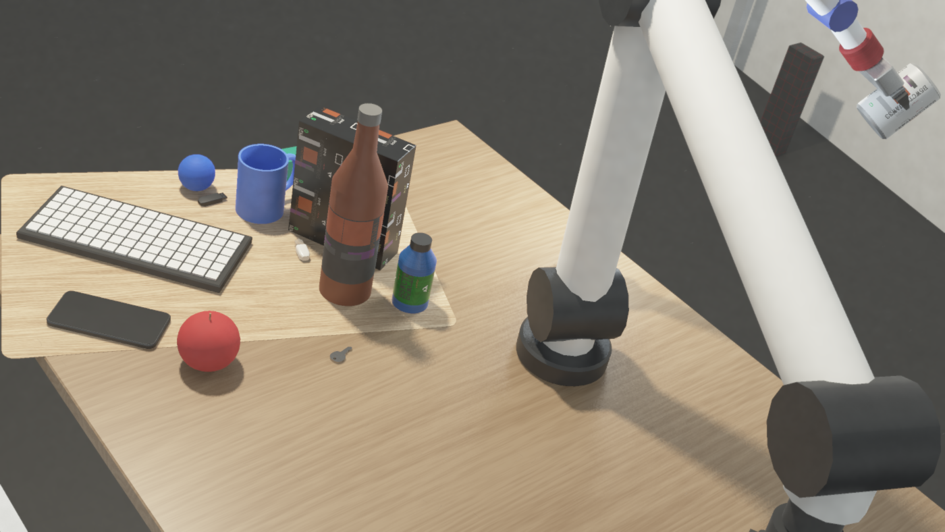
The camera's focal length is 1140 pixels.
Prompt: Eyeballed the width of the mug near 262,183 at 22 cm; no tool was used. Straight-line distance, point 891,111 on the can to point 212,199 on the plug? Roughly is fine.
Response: Roughly 108 cm.

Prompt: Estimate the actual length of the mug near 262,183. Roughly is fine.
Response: 12 cm, roughly.

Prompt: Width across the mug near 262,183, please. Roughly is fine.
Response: 8 cm or so.

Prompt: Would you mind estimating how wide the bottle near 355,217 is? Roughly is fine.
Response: 7 cm, roughly.

